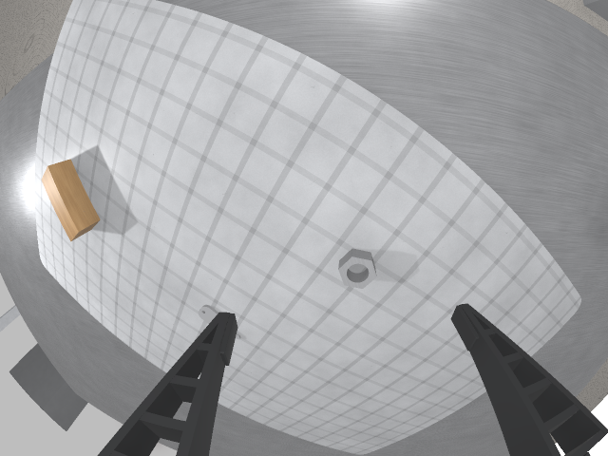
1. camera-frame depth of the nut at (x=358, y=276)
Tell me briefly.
20.2cm.
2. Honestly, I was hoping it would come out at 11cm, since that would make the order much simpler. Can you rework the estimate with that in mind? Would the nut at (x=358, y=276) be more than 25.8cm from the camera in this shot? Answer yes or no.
no
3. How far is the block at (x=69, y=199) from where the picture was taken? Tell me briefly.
Maybe 20.4cm.
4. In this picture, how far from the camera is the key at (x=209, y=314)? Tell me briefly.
Estimated at 25.1cm.
